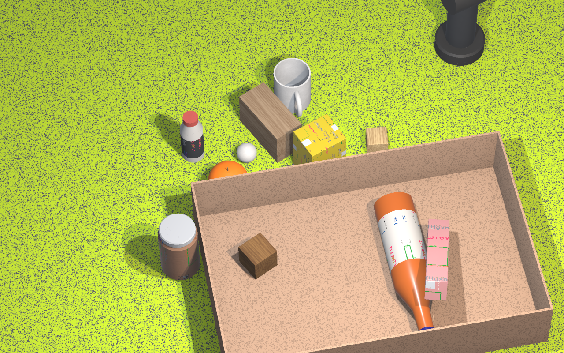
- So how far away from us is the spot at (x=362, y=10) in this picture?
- approximately 433 cm
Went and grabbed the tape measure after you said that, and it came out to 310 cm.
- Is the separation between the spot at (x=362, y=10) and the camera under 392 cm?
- yes
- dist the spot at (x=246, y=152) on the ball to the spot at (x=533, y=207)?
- approximately 41 cm
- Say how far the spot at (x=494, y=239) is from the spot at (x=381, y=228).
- approximately 16 cm
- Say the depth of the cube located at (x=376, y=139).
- approximately 294 cm
